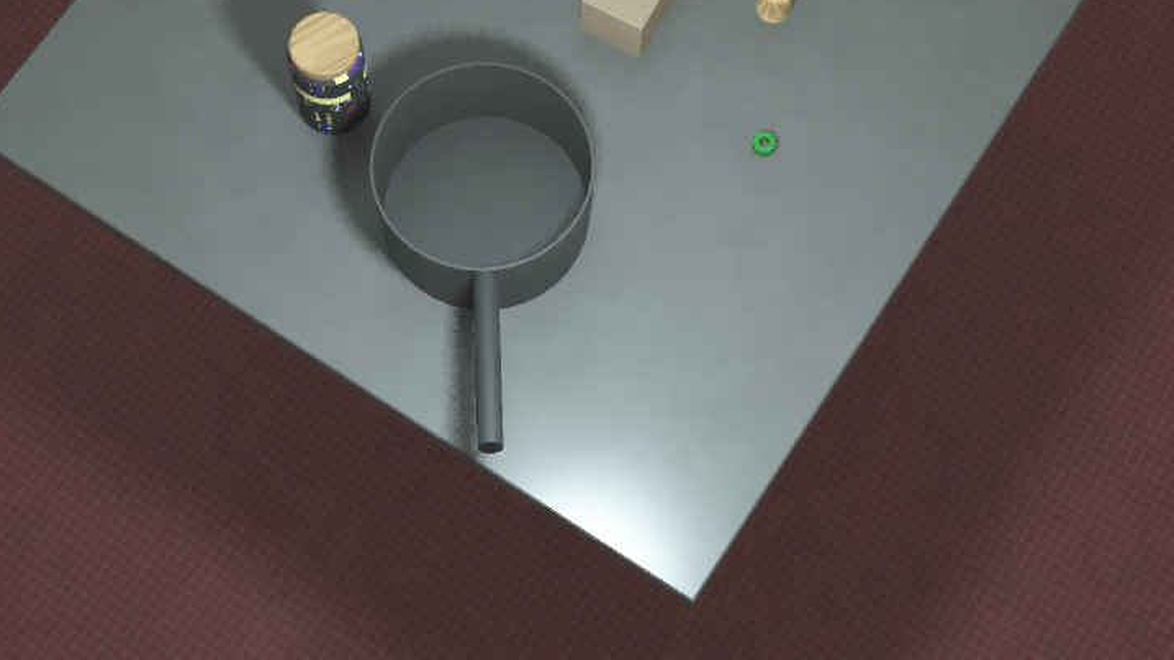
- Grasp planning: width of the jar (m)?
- 0.06 metres.
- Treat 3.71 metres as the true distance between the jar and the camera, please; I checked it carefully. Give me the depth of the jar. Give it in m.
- 3.71 metres.
